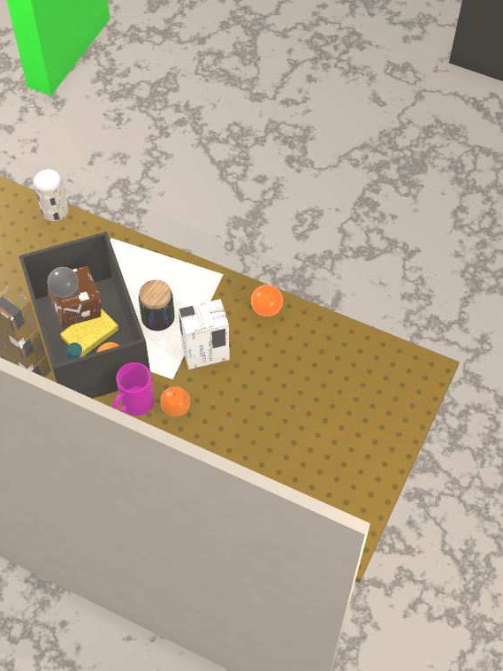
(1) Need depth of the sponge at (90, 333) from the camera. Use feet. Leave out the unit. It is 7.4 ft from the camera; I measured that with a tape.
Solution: 7.4
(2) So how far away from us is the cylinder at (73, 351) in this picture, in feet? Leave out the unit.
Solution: 7.2
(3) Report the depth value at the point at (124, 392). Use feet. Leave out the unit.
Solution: 7
